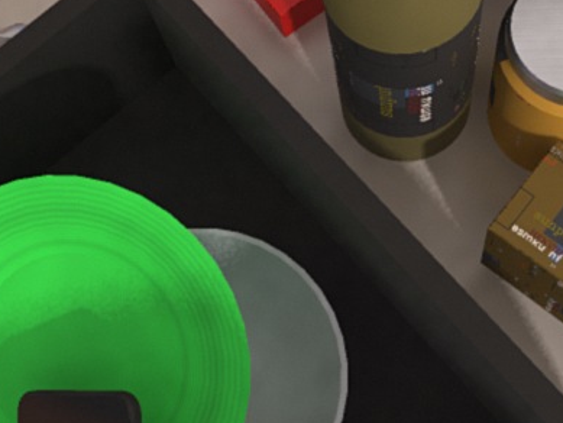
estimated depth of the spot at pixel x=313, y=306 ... 596 mm
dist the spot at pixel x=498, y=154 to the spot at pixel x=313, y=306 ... 149 mm
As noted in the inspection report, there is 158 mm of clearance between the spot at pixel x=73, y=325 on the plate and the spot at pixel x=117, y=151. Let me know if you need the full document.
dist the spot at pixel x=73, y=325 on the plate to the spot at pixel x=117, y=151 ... 158 mm
